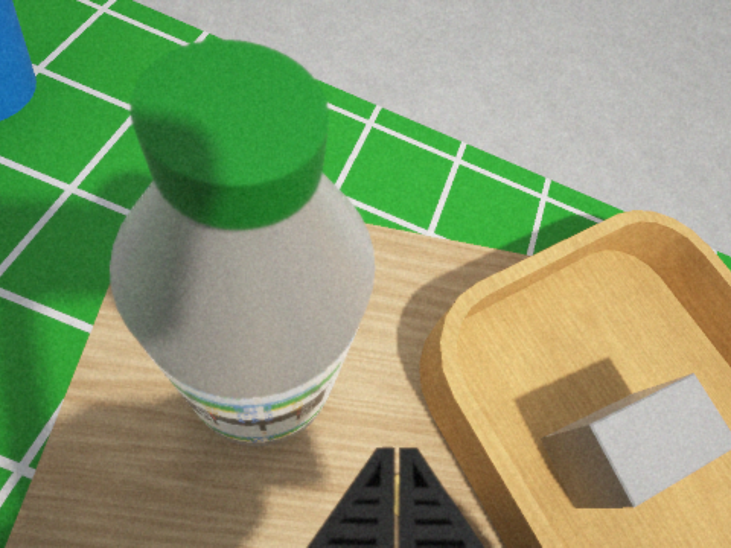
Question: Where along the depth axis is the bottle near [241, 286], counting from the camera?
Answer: Around 9.7 centimeters

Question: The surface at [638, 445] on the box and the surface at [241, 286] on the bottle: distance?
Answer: Around 18.1 centimeters

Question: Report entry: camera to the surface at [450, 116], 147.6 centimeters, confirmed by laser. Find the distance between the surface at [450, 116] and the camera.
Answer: 147.6 centimeters

